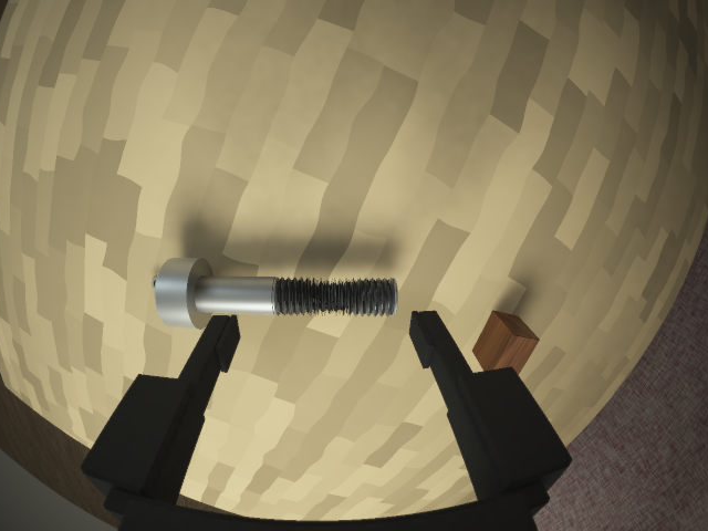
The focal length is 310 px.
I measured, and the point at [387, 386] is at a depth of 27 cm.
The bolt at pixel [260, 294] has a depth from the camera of 18.9 cm.
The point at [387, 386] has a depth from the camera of 27 cm.
